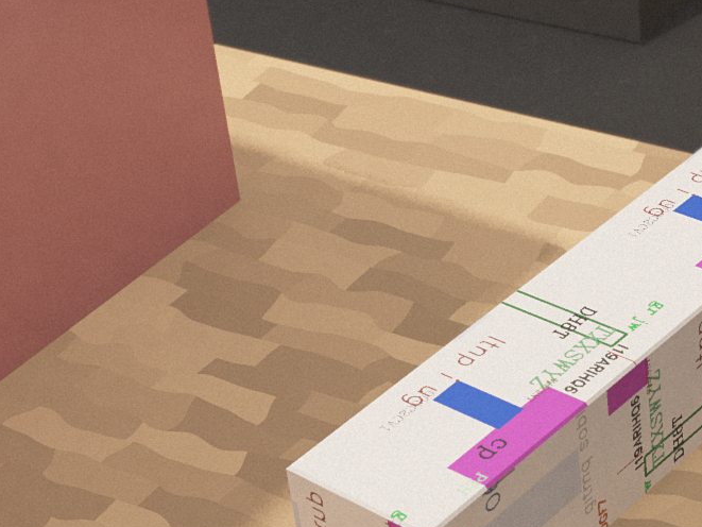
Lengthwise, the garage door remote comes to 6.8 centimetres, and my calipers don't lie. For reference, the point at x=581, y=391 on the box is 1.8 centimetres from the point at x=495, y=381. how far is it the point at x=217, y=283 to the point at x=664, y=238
12.4 centimetres
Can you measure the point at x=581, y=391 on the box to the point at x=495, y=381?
The answer is 1.8 centimetres.
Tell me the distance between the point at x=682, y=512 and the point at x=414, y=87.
131.2 centimetres
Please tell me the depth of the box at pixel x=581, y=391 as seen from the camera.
47.1 centimetres.
